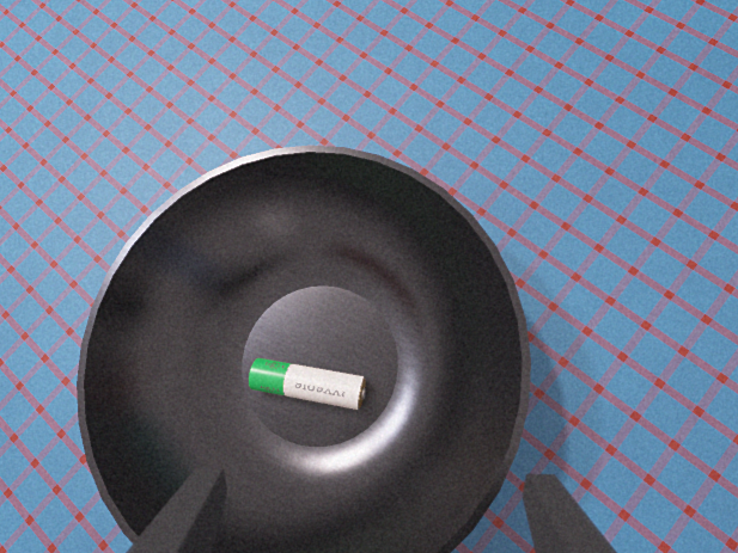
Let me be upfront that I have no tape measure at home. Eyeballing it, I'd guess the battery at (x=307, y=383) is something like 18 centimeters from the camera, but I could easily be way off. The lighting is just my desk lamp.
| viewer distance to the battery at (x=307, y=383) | 21 centimeters |
